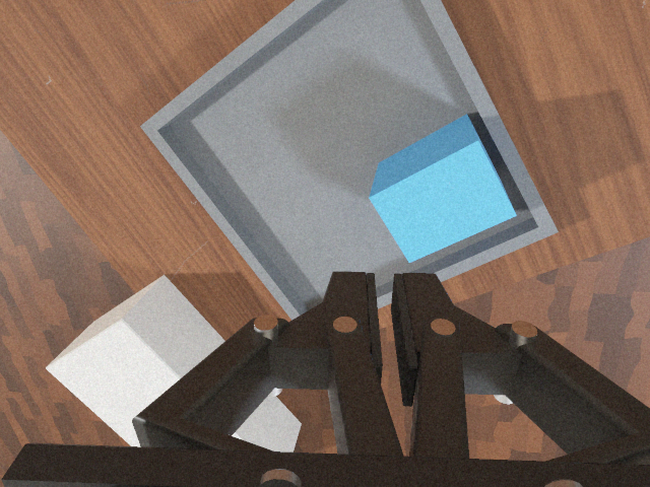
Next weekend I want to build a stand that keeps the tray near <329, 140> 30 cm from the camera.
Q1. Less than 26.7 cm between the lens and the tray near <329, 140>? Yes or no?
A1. Yes.

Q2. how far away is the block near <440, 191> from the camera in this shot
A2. Roughly 18.2 cm.

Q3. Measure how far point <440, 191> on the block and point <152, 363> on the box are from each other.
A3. Roughly 19.3 cm.

